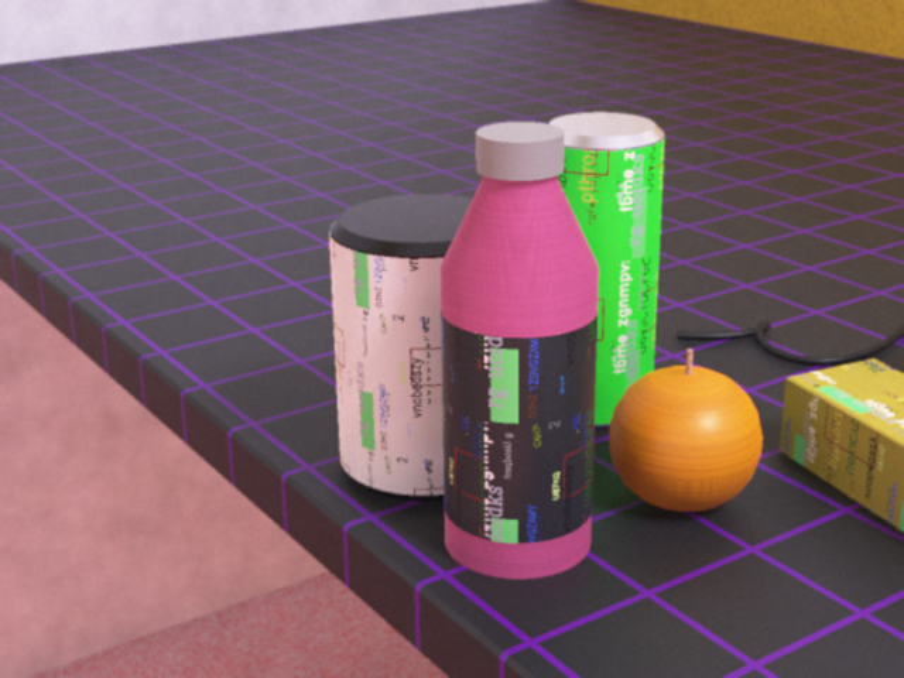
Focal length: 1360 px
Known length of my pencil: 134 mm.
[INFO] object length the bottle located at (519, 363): 164 mm
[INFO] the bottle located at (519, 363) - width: 54 mm
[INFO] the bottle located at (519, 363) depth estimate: 464 mm
